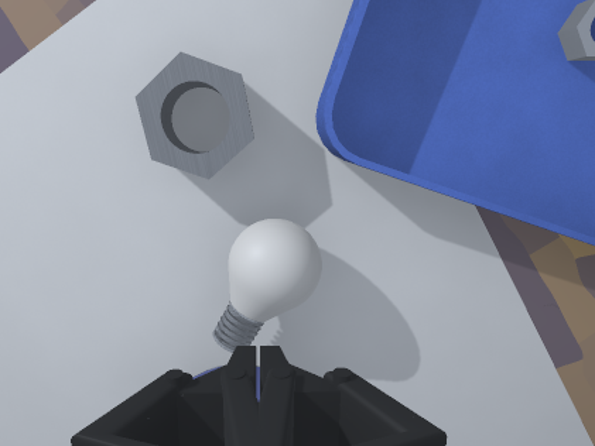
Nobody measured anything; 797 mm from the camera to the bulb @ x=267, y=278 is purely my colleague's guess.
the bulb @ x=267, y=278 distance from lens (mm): 149
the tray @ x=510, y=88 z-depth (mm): 178
